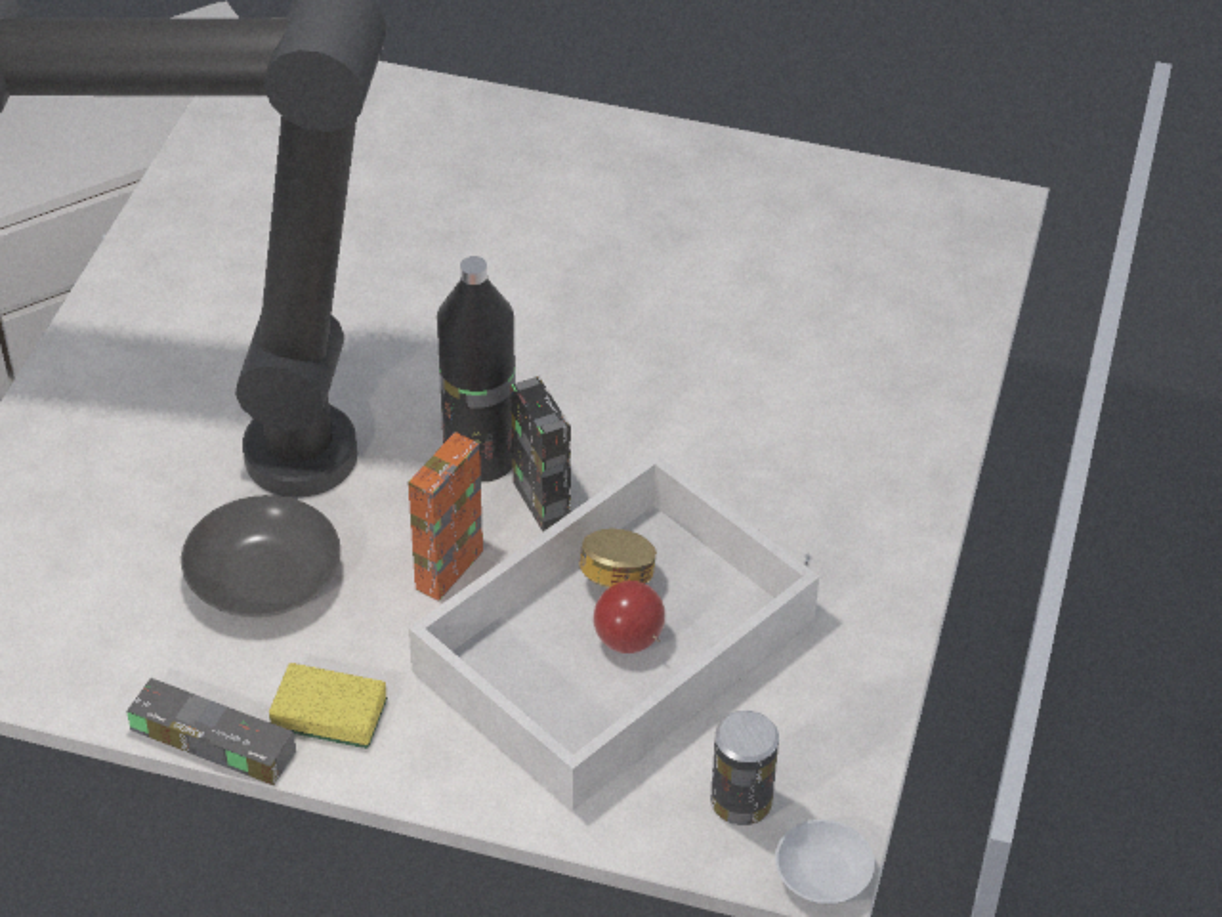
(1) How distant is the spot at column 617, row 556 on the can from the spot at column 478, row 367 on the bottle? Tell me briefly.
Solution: About 27 cm.
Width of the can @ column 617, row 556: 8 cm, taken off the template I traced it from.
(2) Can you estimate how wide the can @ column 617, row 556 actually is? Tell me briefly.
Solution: From what you told me, 8 cm.
